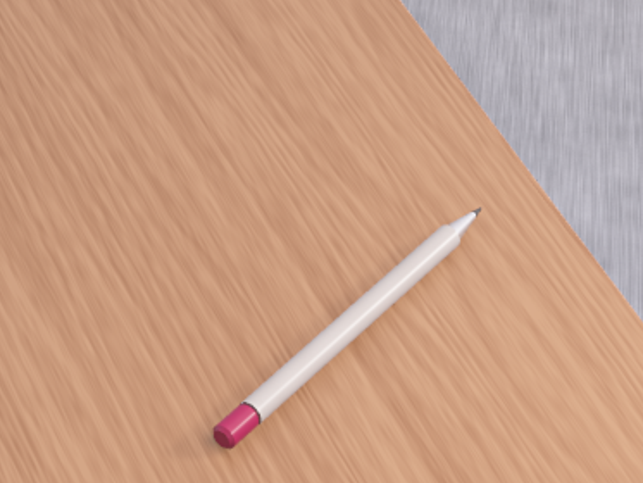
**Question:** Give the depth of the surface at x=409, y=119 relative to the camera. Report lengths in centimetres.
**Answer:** Around 75.3 centimeters

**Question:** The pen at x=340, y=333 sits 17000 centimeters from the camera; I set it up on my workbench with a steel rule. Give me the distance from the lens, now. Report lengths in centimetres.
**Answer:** It looks closer to 67.2 centimeters, so I'd double-check that 17000 centimeters.

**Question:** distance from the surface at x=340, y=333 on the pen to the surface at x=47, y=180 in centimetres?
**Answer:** Around 10.7 centimeters

